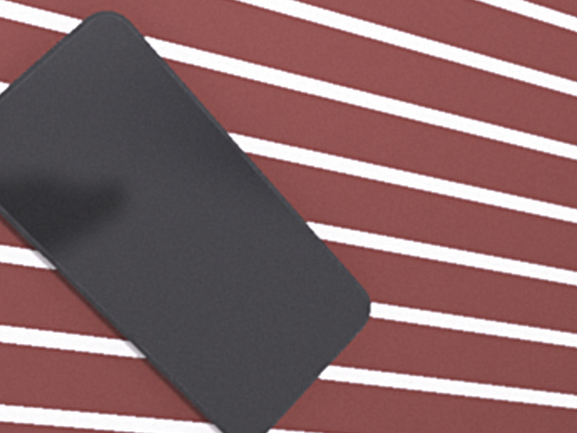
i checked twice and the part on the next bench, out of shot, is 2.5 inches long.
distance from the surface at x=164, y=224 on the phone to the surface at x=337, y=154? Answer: About 2.9 inches
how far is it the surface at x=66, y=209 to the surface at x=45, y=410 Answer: About 2.8 inches
